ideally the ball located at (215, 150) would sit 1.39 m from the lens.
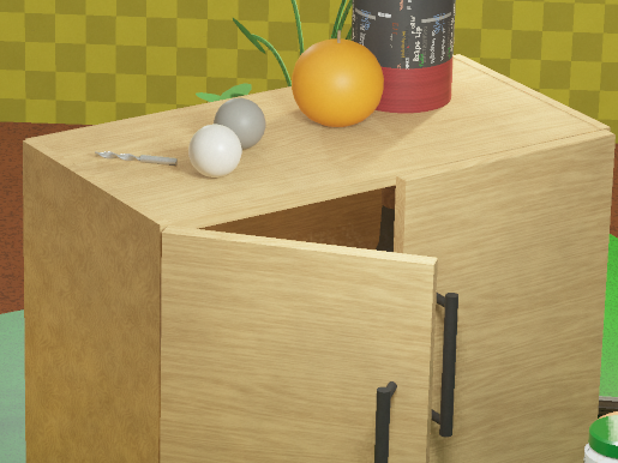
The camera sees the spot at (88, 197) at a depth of 2.78 m.
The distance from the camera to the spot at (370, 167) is 2.82 m.
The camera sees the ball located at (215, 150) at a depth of 2.76 m.
